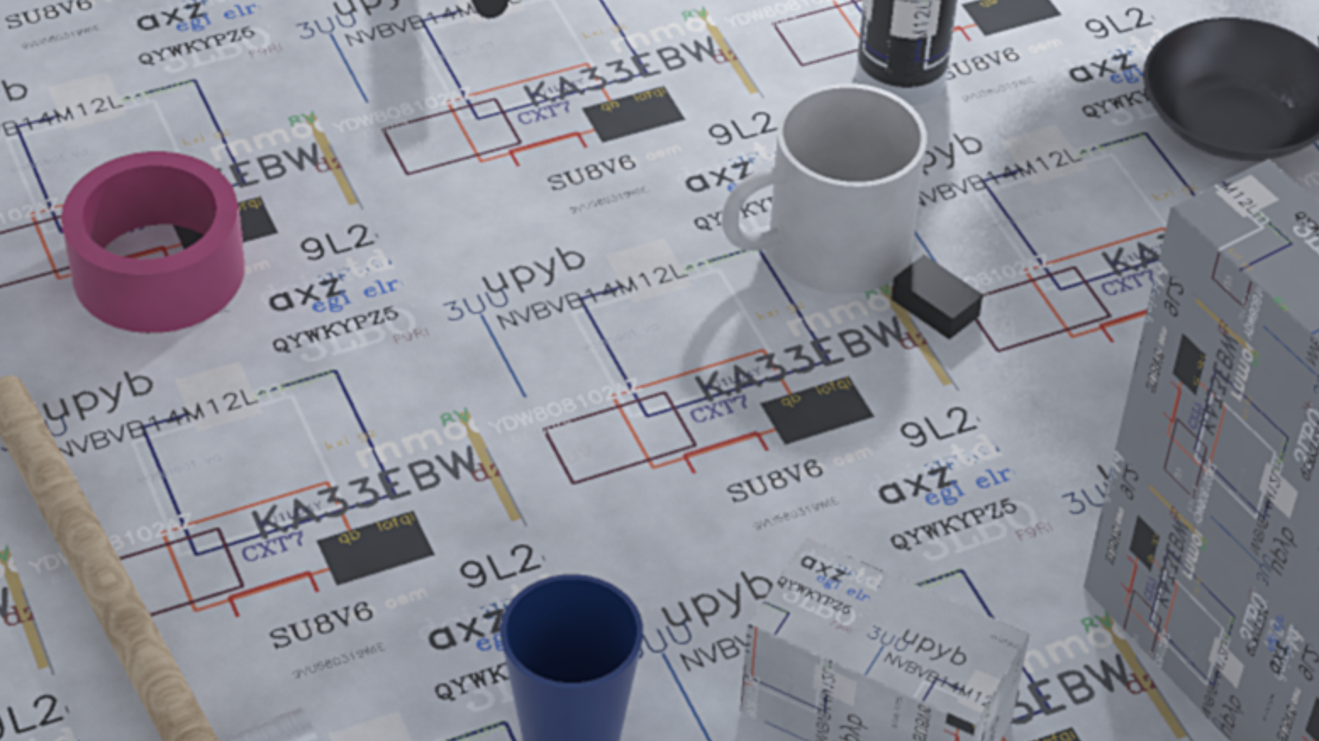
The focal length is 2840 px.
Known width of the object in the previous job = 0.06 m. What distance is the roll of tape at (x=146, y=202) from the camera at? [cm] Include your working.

Real size ≈ 9.6 cm
Opposite edges: (69, 254), (240, 229)
Apparent size = √((240 − 69)² + (254 − 229)²) = 173 px
Depth = focal length × real size ÷ apparent size = 2840 × 9.6 ÷ 173 = 157.6 cm
